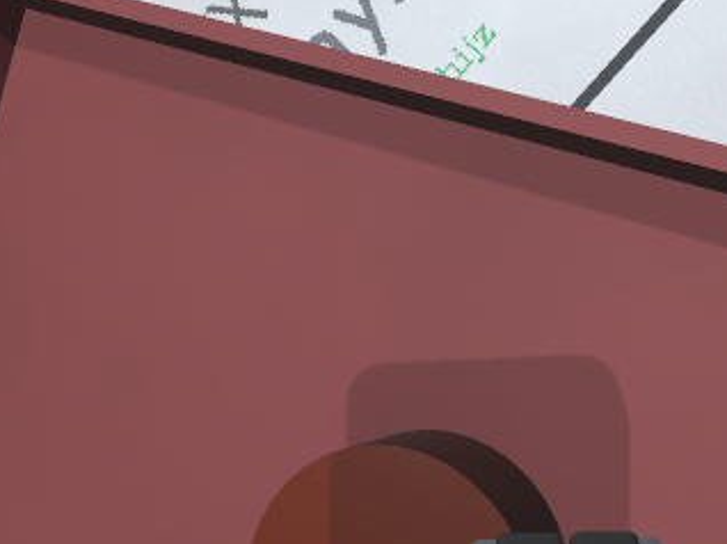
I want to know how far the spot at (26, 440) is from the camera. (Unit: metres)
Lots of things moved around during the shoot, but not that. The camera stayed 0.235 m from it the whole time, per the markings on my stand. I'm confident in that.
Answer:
0.235 meters
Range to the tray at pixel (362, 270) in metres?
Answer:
0.201 meters
